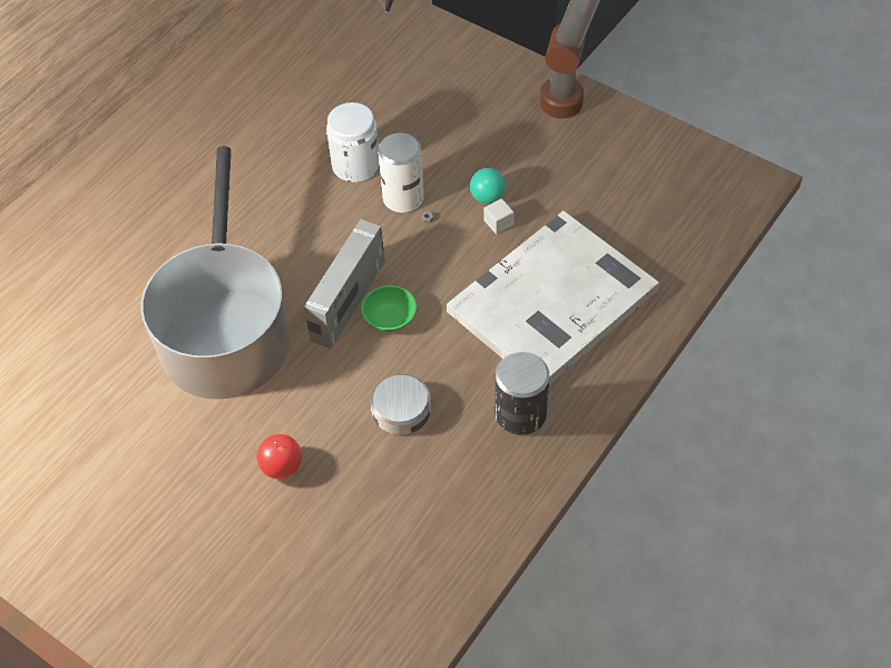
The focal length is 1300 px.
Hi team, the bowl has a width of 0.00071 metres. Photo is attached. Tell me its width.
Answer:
About 0.08 metres, going by the photo. Is 0.00071 metres a typo?
